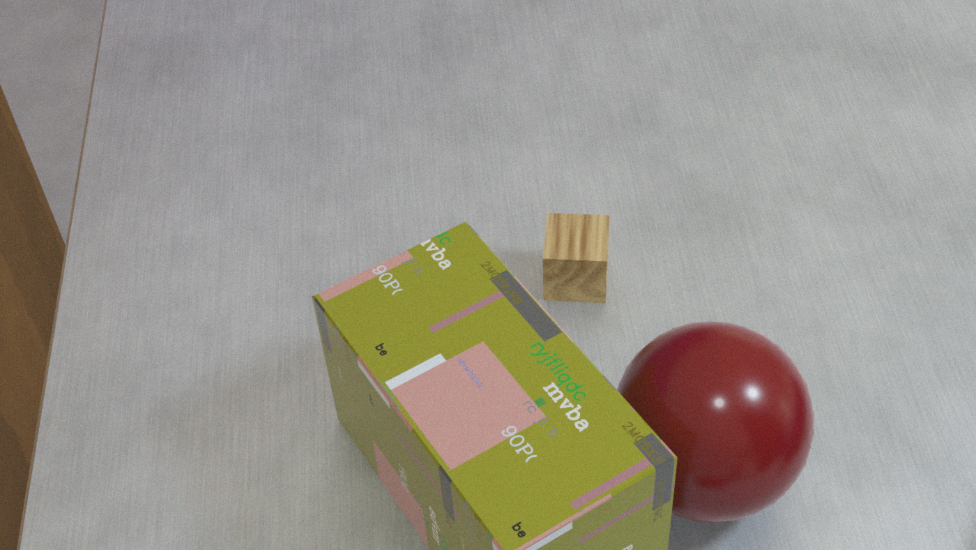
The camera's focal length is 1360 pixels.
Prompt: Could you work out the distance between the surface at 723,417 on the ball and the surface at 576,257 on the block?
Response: roughly 124 mm

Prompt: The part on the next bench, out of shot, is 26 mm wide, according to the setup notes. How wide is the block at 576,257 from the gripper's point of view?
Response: roughly 26 mm

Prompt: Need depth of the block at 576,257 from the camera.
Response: roughly 552 mm

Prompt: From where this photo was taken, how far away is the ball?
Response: roughly 449 mm

